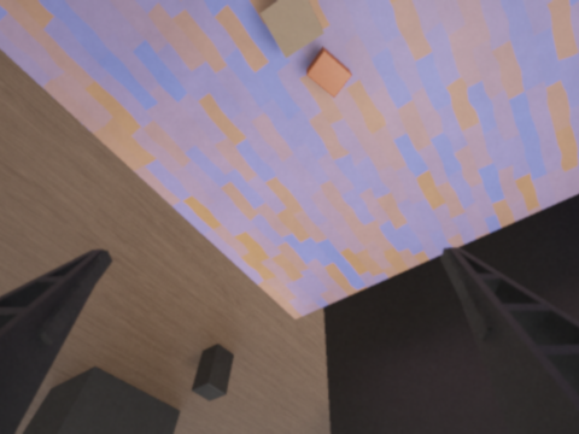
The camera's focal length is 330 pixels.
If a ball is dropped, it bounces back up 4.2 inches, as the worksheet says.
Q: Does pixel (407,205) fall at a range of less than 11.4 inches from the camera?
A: no
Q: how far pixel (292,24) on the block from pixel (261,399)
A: approximately 85.4 inches
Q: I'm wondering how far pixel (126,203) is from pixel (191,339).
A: approximately 32.2 inches
